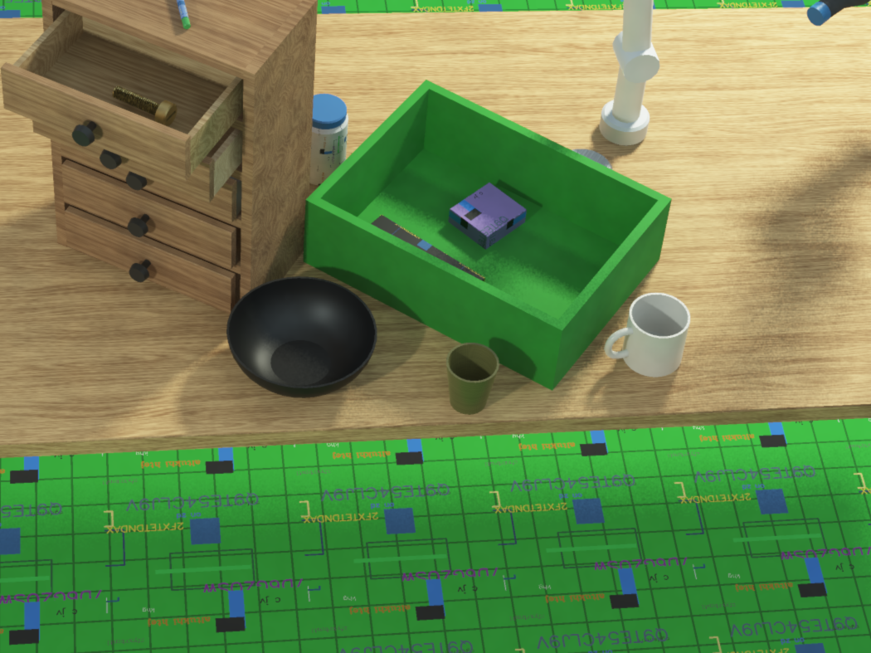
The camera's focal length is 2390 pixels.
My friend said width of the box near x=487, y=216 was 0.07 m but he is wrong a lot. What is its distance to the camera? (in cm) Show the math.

Physical size ≈ 8.7 cm
Edges: (463, 232), (511, 198)
Size in pixels = √((511 − 463)² + (232 − 198)²) = 59 px
Depth = focal length × physical size ÷ size in pixels = 2390 × 8.7 ÷ 59 = 352.4 cm
